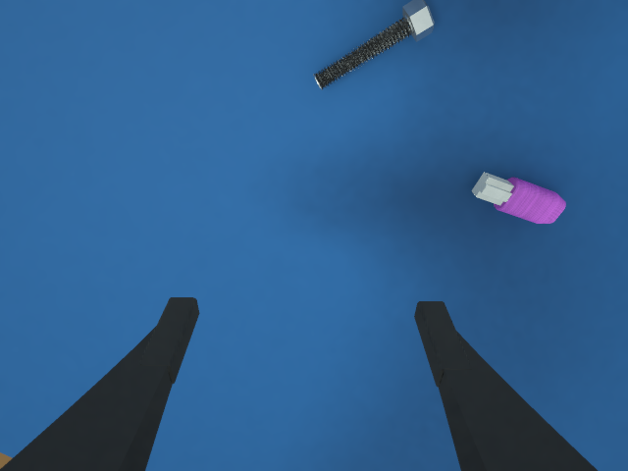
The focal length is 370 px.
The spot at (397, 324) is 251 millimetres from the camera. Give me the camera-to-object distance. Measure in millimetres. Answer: 251 millimetres
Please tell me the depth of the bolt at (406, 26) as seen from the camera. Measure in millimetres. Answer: about 147 millimetres
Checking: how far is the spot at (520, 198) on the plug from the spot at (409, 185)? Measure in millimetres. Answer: about 54 millimetres
